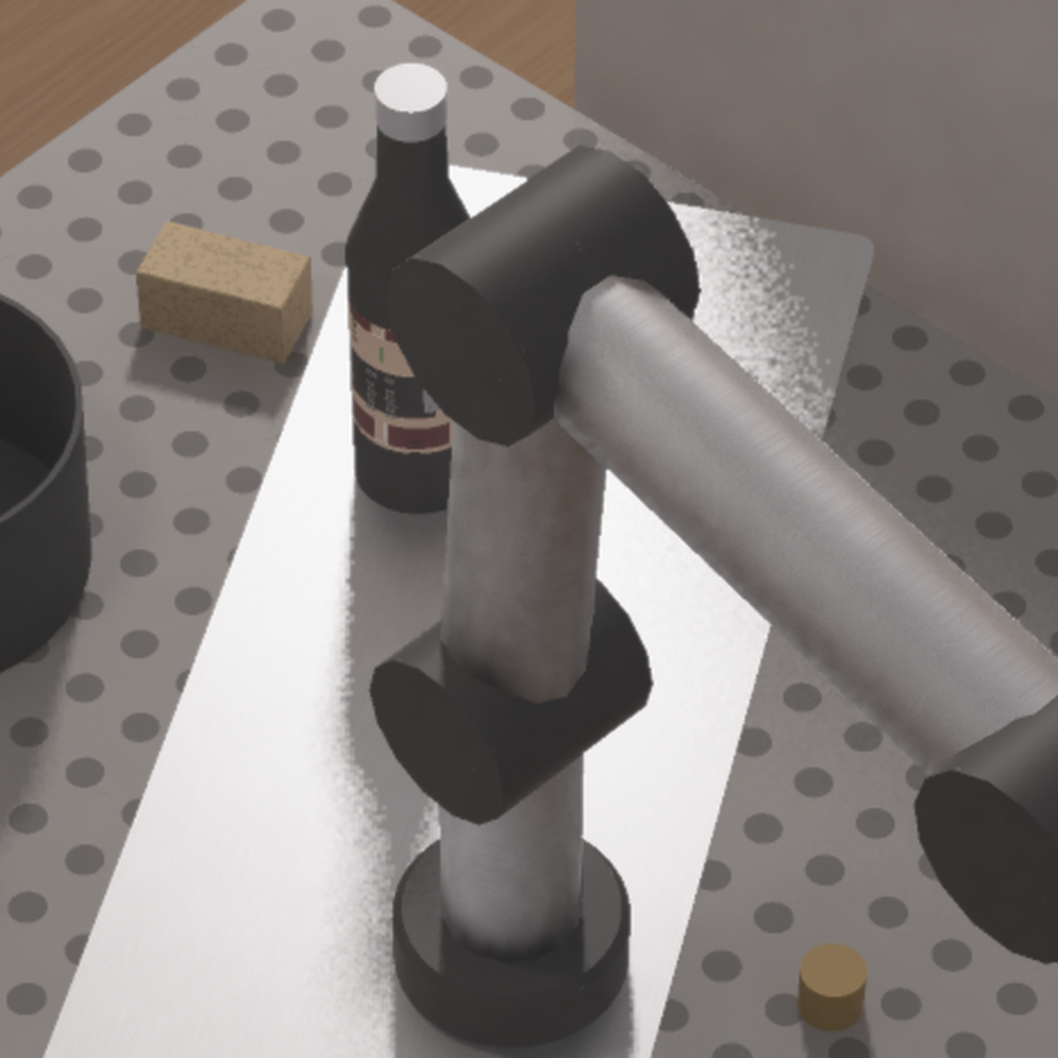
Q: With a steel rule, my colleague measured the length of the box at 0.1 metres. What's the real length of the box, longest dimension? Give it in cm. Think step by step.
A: Real size ≈ 10.0 cm (from the question)
There's nothing to calculate: the length is 10.0 cm.
